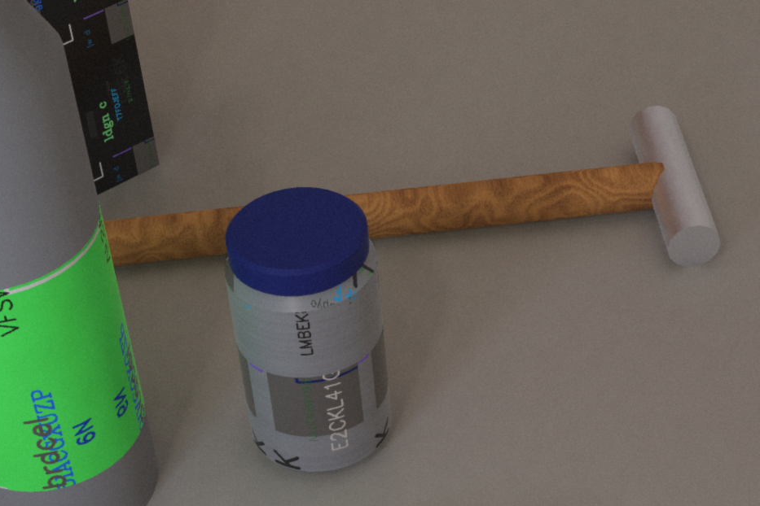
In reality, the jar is 6.6 centimetres wide.
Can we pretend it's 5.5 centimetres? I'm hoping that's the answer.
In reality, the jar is 6.6 centimetres wide.
